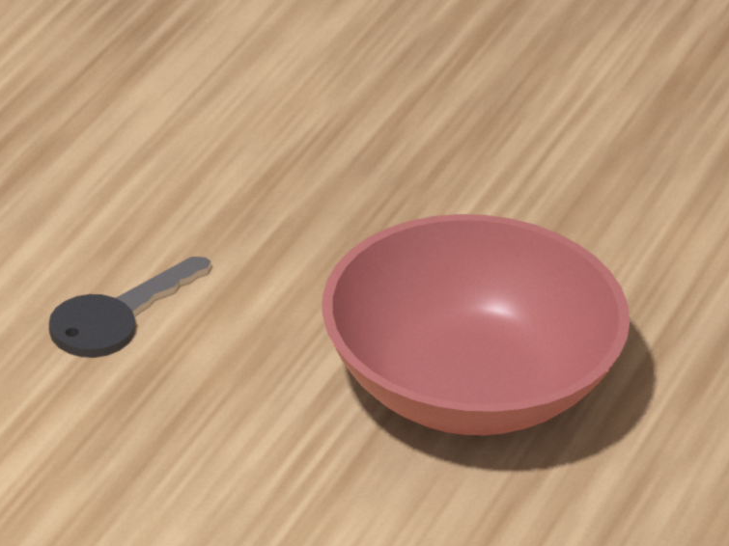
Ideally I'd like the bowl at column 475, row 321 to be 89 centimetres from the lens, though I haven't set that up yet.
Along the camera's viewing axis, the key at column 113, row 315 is 84 centimetres out.
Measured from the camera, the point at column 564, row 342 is 83 centimetres away.
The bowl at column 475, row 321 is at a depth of 85 centimetres.
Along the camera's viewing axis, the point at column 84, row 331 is 84 centimetres out.
